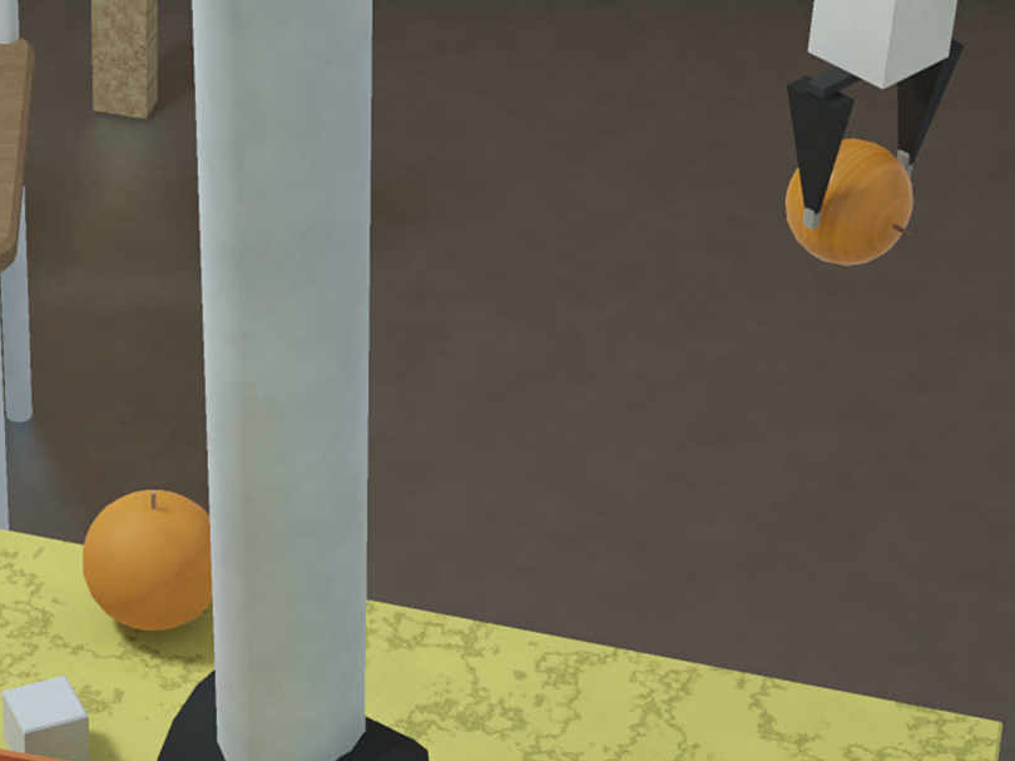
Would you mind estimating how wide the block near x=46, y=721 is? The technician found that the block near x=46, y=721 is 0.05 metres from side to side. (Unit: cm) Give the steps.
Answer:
True span ≈ 5.0 cm (as stated)
No estimate is needed, so the answer is 5.0 cm.
